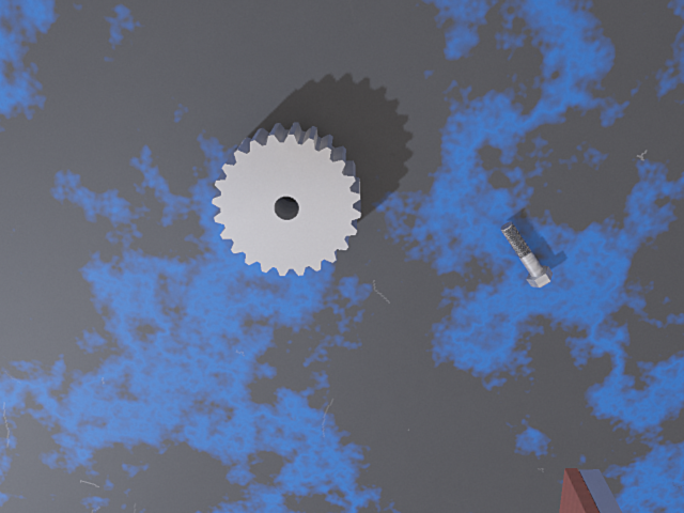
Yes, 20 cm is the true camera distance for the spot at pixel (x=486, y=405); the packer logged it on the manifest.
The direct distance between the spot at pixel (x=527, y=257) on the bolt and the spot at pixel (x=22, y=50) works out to 14 cm.
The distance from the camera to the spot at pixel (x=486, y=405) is 20 cm.
